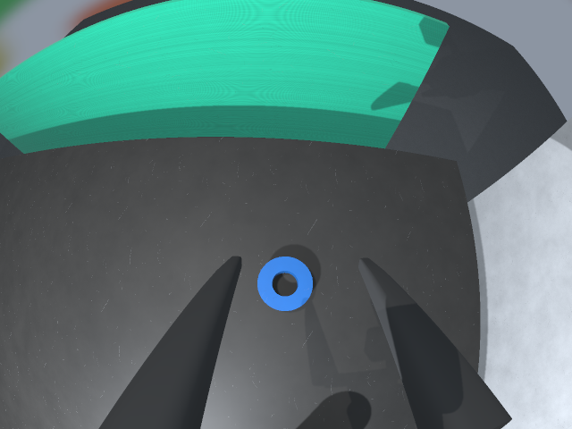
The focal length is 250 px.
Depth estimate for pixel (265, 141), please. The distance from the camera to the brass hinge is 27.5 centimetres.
39.3 centimetres
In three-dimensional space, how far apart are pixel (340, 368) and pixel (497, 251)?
48.3 centimetres
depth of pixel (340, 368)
27 centimetres
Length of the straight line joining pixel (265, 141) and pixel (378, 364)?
37.5 centimetres
